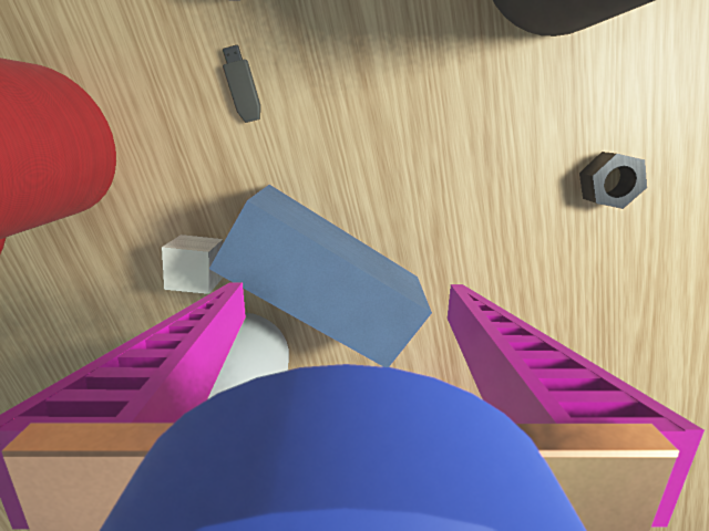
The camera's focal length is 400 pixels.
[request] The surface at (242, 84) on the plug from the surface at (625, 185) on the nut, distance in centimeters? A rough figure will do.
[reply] 20 centimetres.
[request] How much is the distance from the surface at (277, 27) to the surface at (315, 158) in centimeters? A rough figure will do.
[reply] 6 centimetres.
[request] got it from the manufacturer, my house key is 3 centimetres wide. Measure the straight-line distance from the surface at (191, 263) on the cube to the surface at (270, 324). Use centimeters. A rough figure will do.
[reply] 6 centimetres.
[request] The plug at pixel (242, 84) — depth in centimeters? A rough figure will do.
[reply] 20 centimetres.
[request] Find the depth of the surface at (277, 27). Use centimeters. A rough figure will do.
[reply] 19 centimetres.
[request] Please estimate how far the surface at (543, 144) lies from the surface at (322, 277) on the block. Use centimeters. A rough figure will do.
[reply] 14 centimetres.
